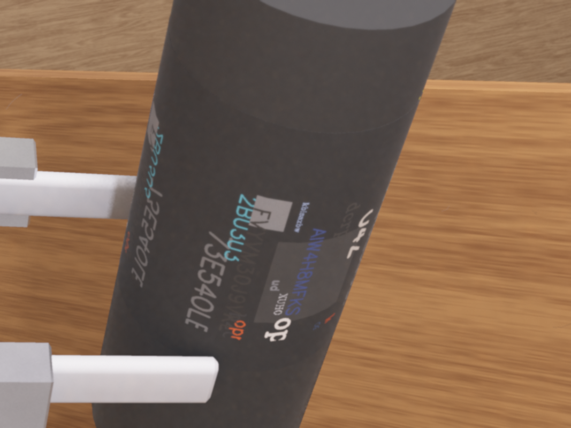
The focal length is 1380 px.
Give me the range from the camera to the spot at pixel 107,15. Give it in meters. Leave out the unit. 2.571
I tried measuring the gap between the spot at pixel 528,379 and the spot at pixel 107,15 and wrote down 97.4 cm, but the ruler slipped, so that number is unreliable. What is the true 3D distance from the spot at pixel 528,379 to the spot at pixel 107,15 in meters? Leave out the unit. 1.925
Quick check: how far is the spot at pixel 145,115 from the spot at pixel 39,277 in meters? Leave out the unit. 0.176
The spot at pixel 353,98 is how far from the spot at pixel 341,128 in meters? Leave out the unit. 0.012
